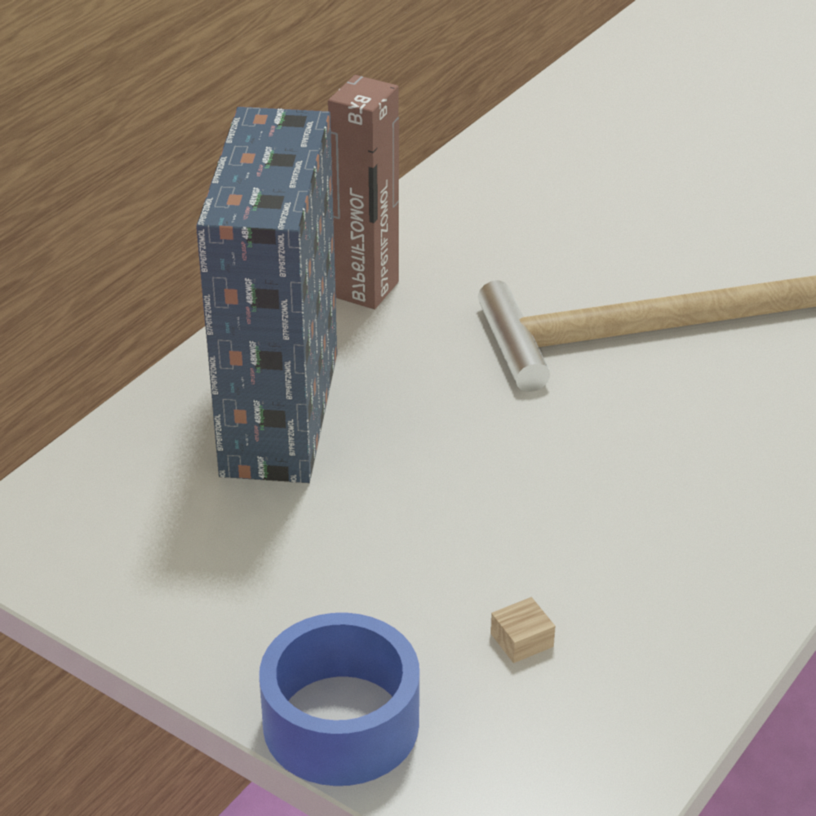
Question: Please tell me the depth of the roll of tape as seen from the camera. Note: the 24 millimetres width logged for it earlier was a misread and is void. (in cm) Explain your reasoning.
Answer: True span ≈ 9.3 cm
Opposite edges: (261, 703), (419, 694)
Apparent span = √((419 - 261)² + (703 - 694)²) = 158 px
Focal length ≈ 1760 px
Distance from the camera = focal length · true span / apparent span = 1760 · 9.3 / 158 = 103.6 cm
